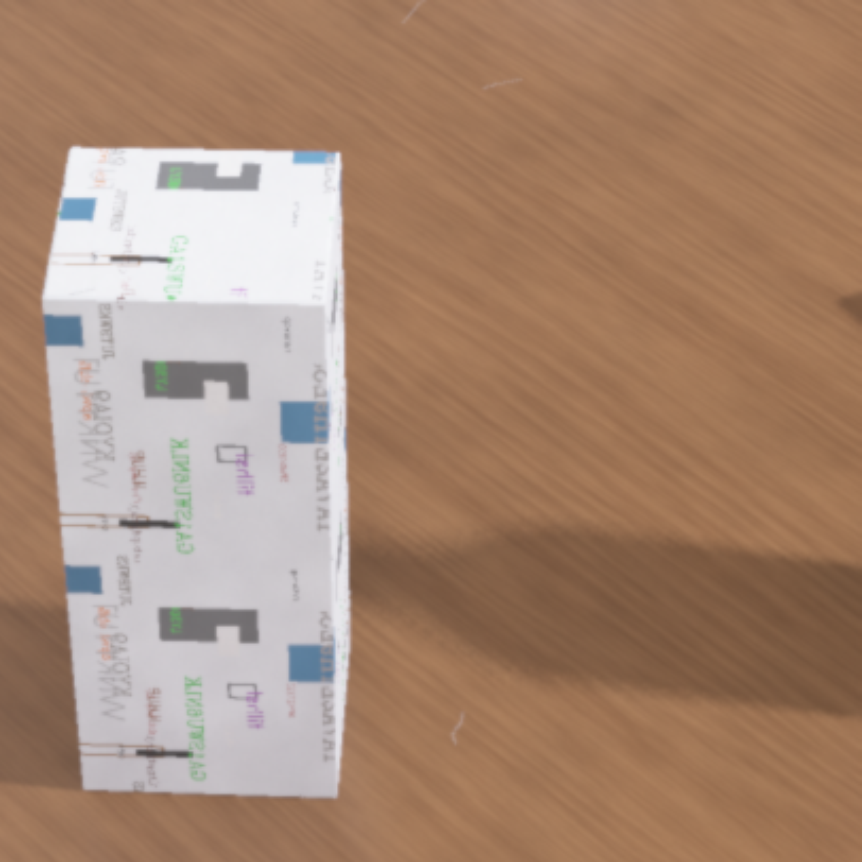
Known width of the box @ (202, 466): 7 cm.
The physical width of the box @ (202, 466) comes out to 7 cm.
